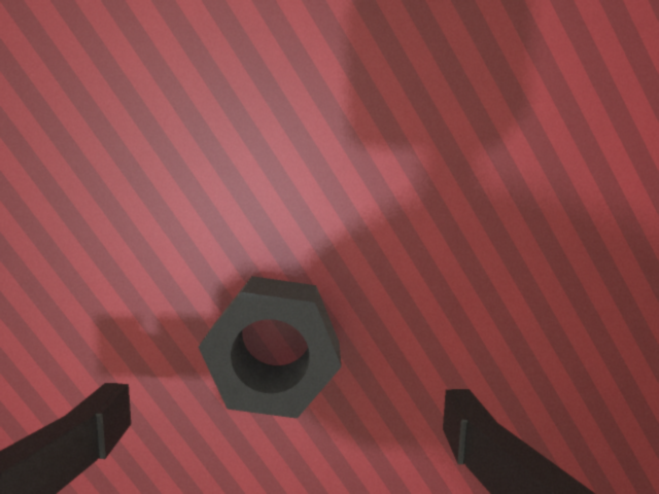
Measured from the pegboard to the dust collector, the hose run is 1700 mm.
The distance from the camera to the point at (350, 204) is 154 mm.
